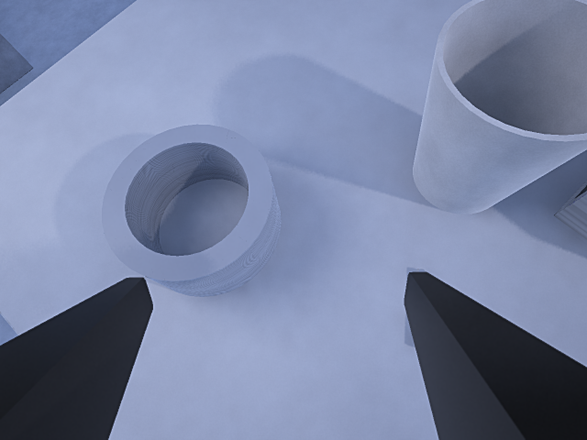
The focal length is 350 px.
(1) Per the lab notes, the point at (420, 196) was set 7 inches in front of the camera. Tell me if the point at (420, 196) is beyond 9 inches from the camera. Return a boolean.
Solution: False
